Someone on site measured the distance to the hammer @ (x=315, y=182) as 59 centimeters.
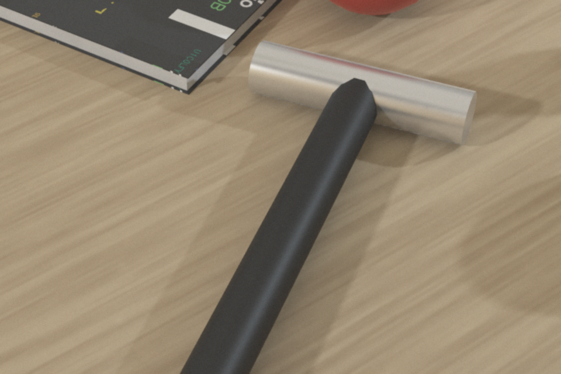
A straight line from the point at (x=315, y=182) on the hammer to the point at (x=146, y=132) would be 11 centimeters long.
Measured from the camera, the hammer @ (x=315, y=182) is 59 centimeters away.
